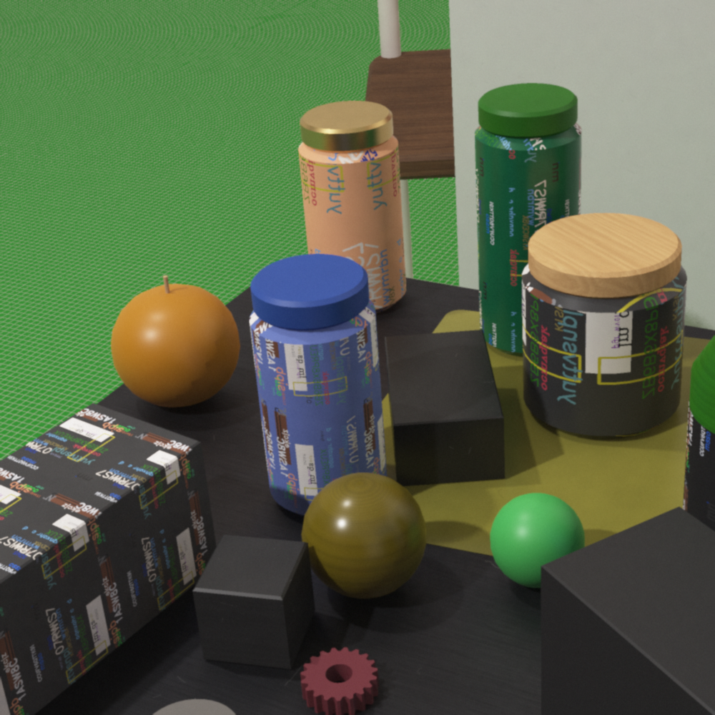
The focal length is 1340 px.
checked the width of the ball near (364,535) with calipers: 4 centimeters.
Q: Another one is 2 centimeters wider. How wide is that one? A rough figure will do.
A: 6 centimeters
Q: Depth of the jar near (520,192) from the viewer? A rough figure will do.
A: 56 centimeters
